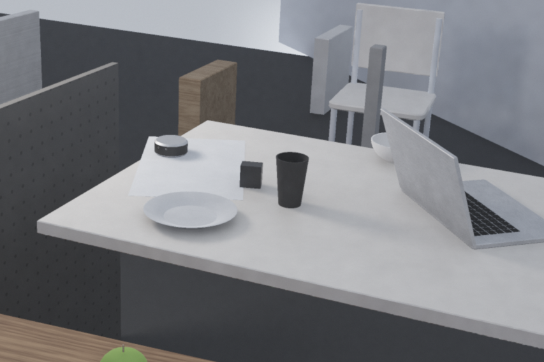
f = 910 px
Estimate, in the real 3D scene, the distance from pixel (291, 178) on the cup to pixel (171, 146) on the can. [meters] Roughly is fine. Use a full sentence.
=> From pixel (291, 178) on the cup to pixel (171, 146) on the can it is 0.4 meters.
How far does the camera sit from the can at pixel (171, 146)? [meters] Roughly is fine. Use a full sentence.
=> The camera is separated from the can at pixel (171, 146) by 2.3 meters.
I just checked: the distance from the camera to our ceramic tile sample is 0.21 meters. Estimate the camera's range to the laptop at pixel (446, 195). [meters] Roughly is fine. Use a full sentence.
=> In camera coordinates, the laptop at pixel (446, 195) has a depth of 1.9 meters.
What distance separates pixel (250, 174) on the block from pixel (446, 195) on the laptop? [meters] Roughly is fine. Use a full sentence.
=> From pixel (250, 174) on the block to pixel (446, 195) on the laptop it is 0.5 meters.
